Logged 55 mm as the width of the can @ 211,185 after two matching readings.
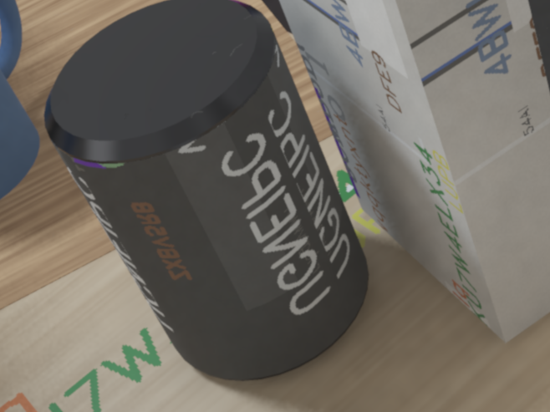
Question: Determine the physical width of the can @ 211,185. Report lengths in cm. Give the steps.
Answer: Real size = 5.5 cm (your figure)
There's nothing to calculate: the width is 5.5 cm.
